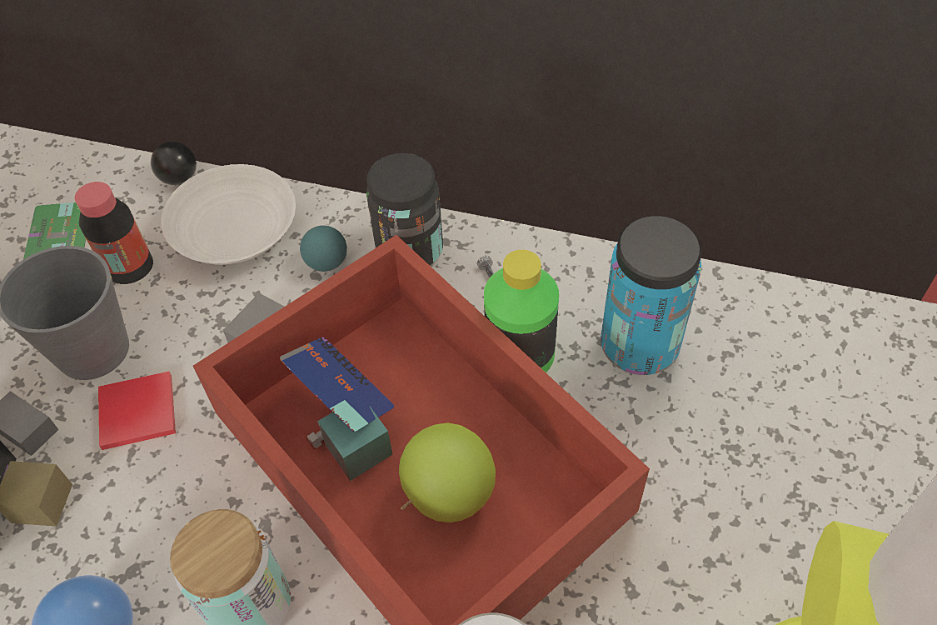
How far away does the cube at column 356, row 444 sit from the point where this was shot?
about 29.1 in

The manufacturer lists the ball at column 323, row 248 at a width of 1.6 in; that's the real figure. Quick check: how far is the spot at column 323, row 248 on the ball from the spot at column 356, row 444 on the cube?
about 7.9 in

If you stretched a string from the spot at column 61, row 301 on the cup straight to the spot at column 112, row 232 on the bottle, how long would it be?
about 2.8 in

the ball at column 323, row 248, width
1.6 in

